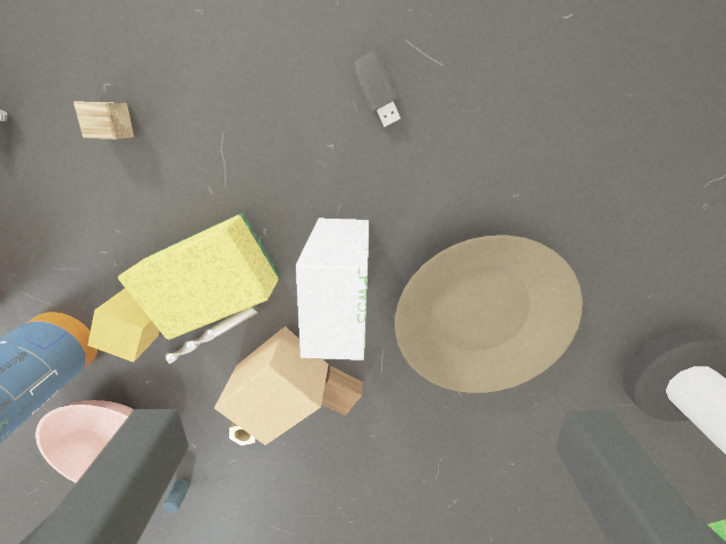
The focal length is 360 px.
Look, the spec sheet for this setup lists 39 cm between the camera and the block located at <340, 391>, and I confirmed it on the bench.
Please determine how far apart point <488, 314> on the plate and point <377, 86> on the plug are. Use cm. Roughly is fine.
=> 24 cm
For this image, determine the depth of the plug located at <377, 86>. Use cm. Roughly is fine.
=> 27 cm
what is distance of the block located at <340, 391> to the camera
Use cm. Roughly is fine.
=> 39 cm
